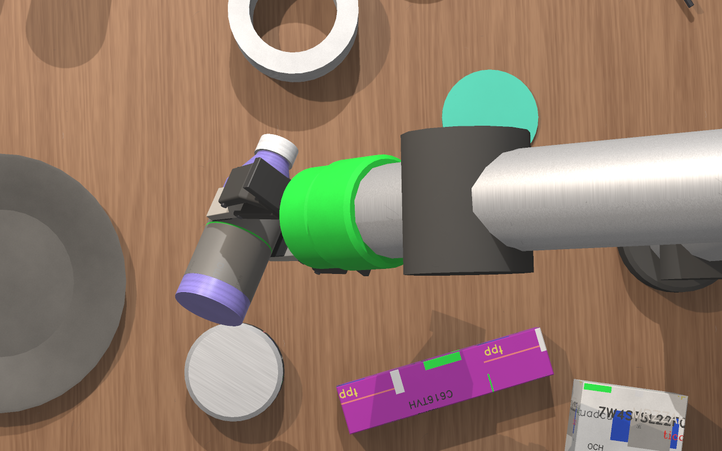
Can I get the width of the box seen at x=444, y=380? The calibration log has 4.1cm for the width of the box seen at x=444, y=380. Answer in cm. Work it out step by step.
Actual size = 4.1 cm (as stated)
Answer: 4.1 cm
